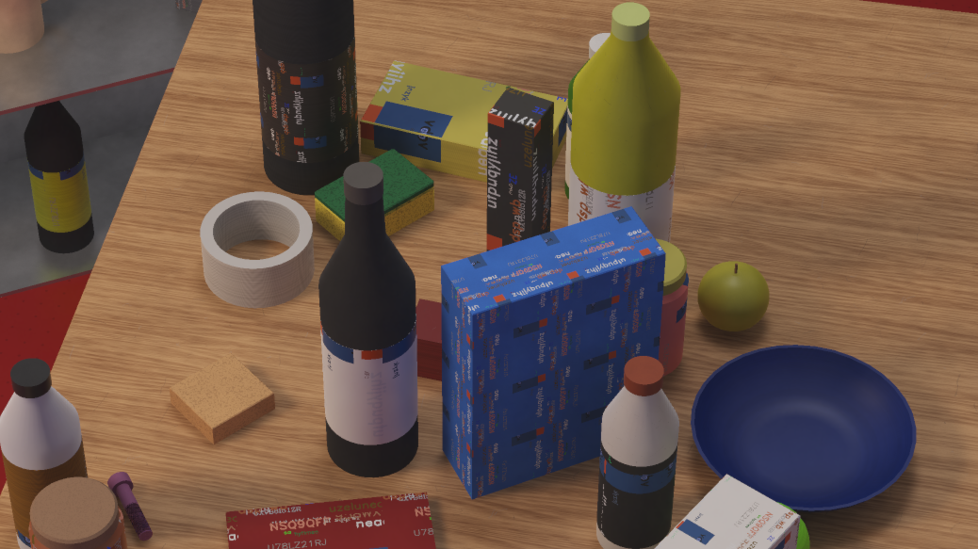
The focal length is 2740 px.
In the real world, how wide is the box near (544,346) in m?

Just about 0.18 m.

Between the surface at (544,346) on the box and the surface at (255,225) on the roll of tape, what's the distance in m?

I'd say 0.4 m.

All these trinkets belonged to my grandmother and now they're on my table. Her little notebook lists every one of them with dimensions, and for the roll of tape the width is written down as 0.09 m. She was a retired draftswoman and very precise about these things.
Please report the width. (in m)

0.09 m wide.

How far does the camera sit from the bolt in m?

The depth is 2.08 m.

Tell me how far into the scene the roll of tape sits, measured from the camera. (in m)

Depth: 2.29 m.

